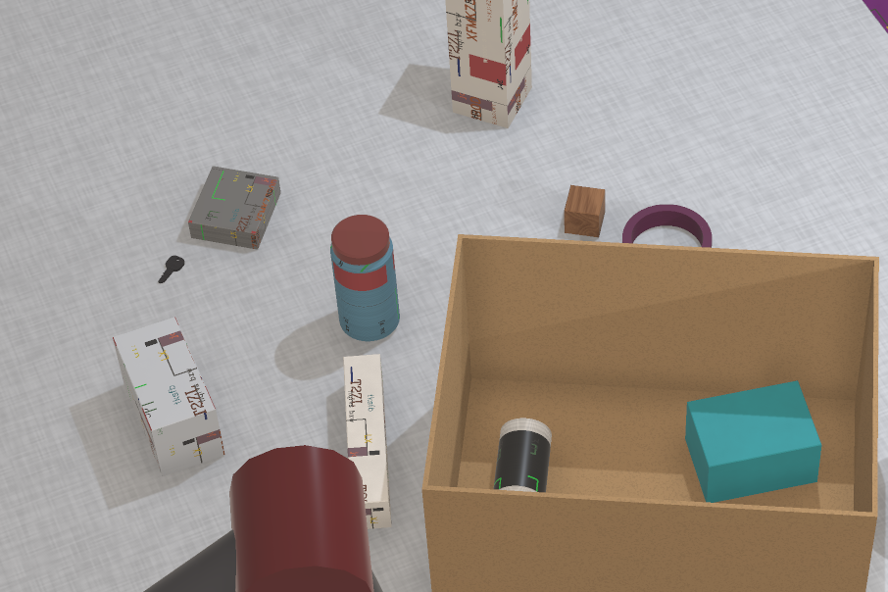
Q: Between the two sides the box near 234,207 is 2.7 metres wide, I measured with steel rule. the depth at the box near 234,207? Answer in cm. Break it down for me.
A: 2.7 metres can't be right, so I'll go by the picture.
True span ~ 8.3 cm
Edges: (197, 200), (272, 214)
Apparent span = sqrt((272 - 197)**2 + (214 - 200)**2) = 76 px
Focal length ~ 2480 px
Depth = focal length * true span / apparent span = 2480 * 8.3 / 76 = 270.8 cm
